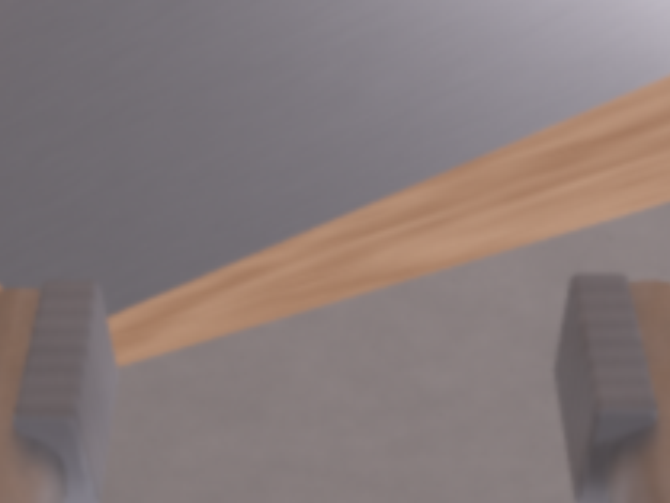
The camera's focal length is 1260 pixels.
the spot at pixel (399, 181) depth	37.1 centimetres
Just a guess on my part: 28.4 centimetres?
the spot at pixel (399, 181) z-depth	37.1 centimetres
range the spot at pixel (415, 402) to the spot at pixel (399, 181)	162.7 centimetres
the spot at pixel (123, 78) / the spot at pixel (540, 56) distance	11.4 centimetres
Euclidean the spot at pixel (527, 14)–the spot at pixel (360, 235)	9.6 centimetres
